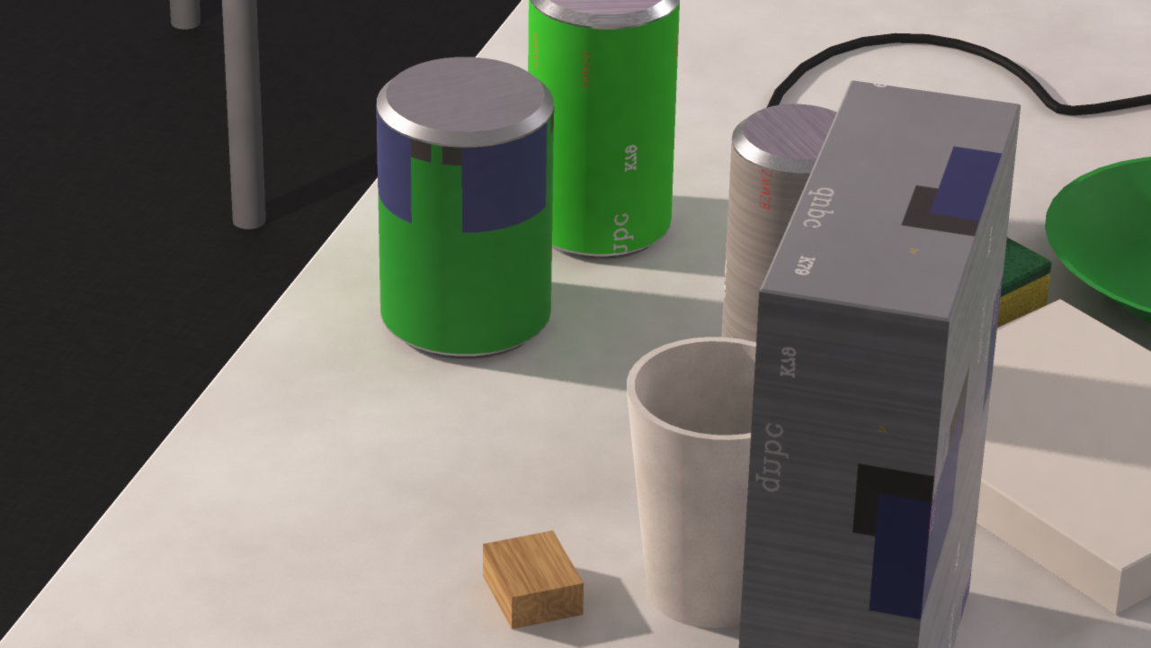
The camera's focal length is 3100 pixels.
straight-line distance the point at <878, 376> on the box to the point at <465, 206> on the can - 34 cm.
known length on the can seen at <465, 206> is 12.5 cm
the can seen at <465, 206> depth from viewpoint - 125 cm.
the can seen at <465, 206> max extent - 12.5 cm.
